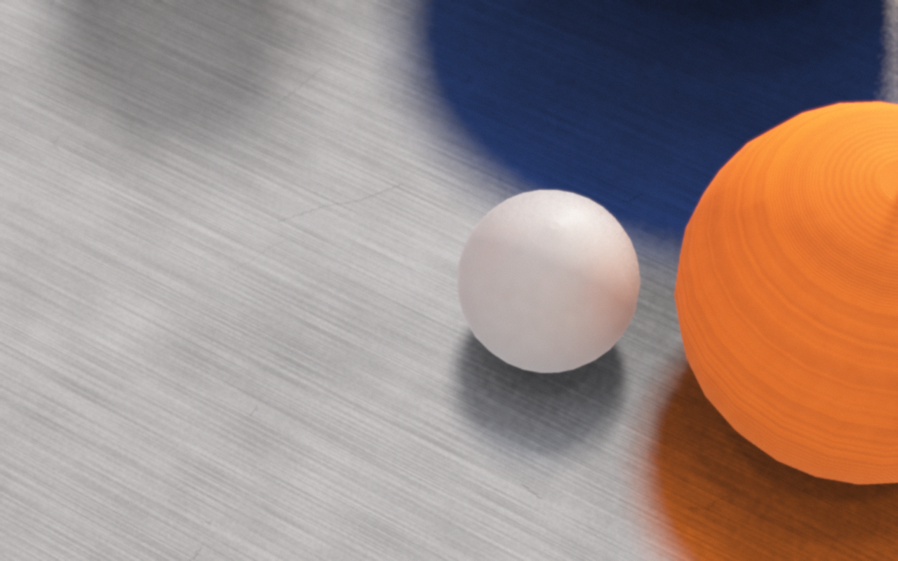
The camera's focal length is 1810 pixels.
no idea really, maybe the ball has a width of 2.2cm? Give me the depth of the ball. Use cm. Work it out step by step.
Physical size ~ 3.9 cm
Edge pixels: (457, 281), (640, 281)
Apparent size = 640 - 457 = 183 px
Distance from the camera = focal length * physical size / apparent size = 1810 * 3.9 / 183 = 38.6 cm
